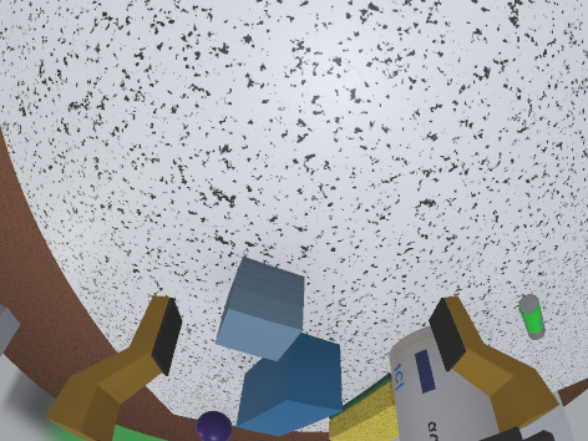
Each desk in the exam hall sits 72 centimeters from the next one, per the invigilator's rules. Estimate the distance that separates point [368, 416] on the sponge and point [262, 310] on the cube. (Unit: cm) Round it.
The distance is about 16 centimeters.
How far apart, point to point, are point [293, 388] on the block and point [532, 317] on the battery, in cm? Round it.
The distance is about 15 centimeters.
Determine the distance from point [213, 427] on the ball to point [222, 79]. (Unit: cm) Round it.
Just about 30 centimeters.
